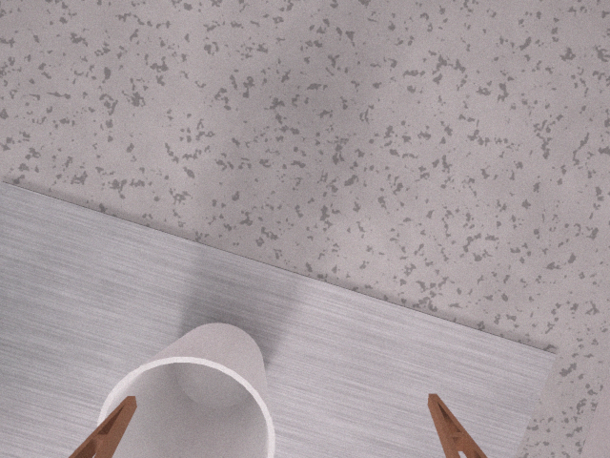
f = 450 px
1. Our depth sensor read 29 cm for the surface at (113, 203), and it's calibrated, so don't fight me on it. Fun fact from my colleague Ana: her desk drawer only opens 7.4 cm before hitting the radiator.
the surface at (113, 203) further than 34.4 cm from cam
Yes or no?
no
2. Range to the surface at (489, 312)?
~30 cm
